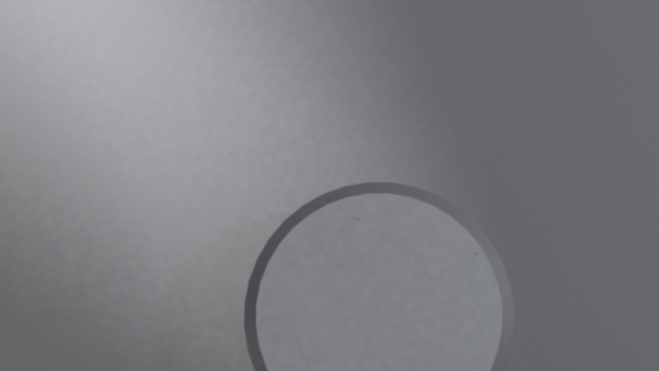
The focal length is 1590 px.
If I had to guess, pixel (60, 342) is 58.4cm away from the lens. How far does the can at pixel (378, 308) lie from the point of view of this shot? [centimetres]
49.6
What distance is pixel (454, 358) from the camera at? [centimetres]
49.4
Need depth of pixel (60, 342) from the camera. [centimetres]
53.4
